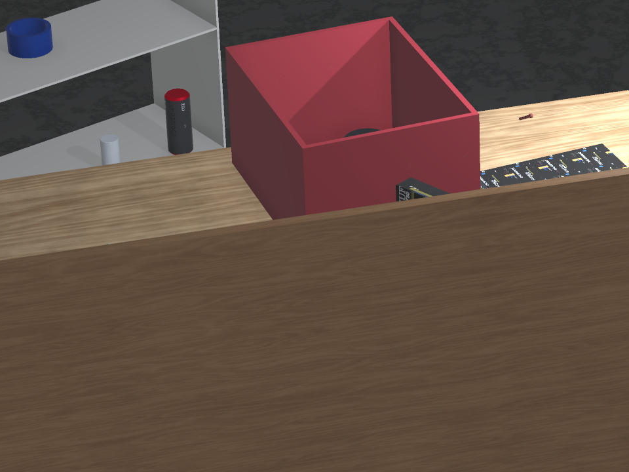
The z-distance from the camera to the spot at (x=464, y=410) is 4.71 m.
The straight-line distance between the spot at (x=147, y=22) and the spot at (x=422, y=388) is 2.05 m.
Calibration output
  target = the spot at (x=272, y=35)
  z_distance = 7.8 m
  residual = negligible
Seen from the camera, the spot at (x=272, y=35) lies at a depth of 7.8 m.
